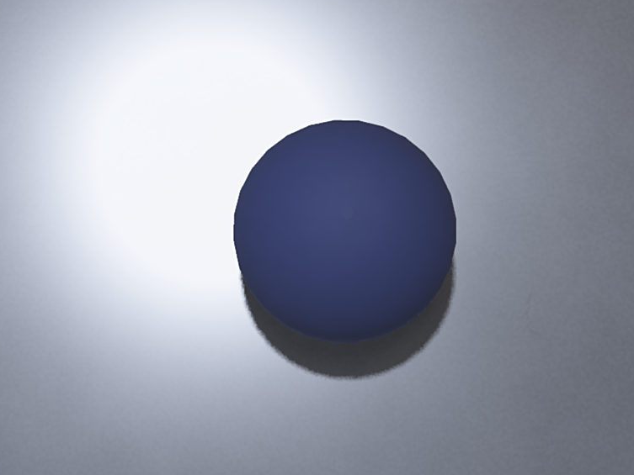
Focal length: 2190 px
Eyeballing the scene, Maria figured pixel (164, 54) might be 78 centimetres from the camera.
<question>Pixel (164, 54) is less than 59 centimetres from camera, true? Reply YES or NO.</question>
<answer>YES</answer>
